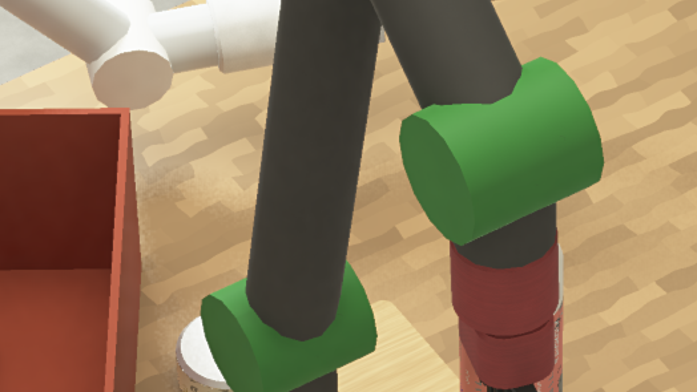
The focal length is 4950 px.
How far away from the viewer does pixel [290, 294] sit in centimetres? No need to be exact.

Around 344 cm.

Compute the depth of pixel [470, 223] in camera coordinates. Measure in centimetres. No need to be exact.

304 cm from the camera.

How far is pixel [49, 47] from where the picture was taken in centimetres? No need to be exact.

Around 504 cm.

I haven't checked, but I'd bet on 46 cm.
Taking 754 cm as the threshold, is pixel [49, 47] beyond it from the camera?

Nope

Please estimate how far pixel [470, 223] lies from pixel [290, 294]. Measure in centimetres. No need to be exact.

They're about 42 cm apart.

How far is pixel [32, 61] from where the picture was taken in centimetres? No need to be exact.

Pixel [32, 61] sits about 503 cm away.

